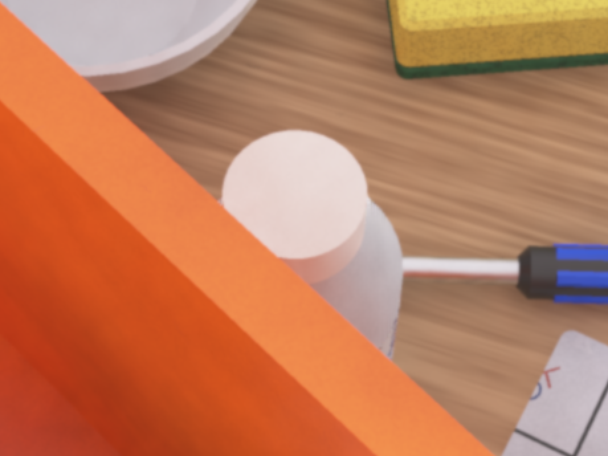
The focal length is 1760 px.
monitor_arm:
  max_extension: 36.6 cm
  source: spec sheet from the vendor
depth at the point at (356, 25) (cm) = 51.9
